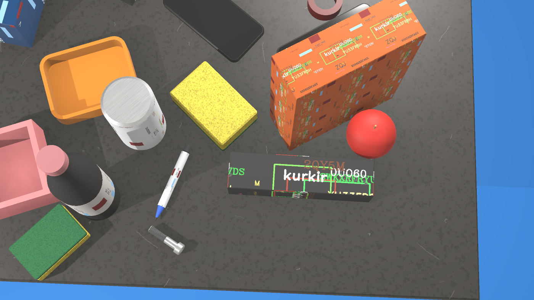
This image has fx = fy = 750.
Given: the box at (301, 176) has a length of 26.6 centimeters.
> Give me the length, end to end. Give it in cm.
26.6
